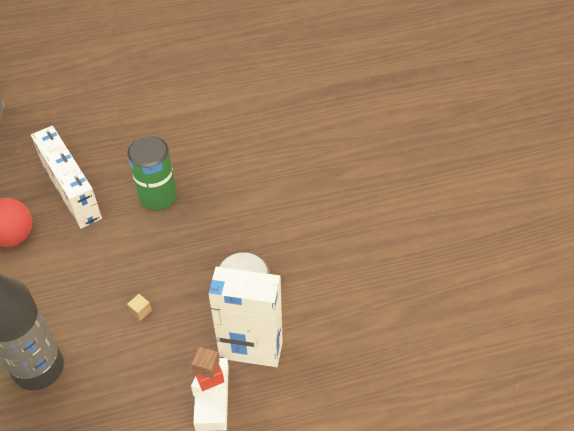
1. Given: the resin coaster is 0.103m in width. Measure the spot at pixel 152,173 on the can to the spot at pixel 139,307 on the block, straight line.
0.217m
